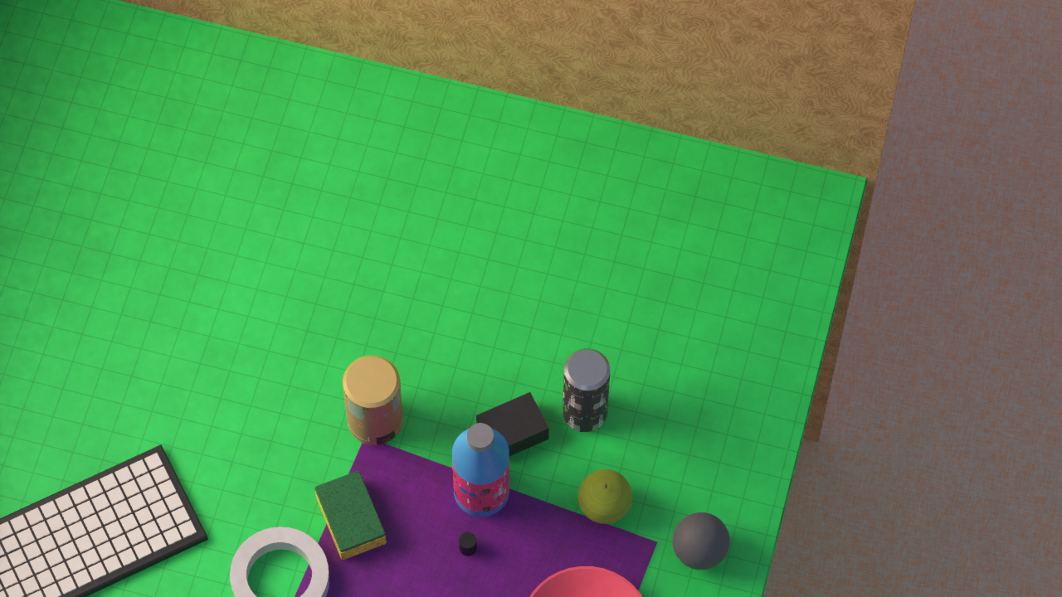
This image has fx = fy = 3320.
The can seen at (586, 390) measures 0.05 meters across.
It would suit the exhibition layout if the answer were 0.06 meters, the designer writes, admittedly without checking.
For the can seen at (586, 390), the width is 0.05 meters.
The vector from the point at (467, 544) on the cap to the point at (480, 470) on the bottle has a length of 0.12 meters.
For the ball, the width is 0.07 meters.
